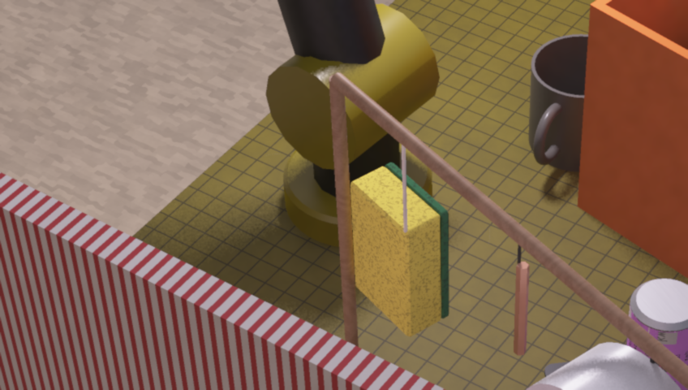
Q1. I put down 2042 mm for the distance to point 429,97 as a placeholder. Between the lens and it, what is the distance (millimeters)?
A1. 1488 mm

